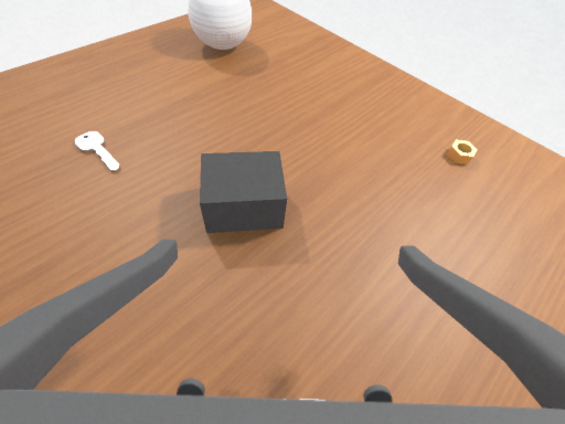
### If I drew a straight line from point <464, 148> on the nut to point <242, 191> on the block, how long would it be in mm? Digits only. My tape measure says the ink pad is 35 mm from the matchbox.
211

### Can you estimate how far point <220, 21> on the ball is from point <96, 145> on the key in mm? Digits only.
171

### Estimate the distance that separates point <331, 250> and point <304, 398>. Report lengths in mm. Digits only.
93

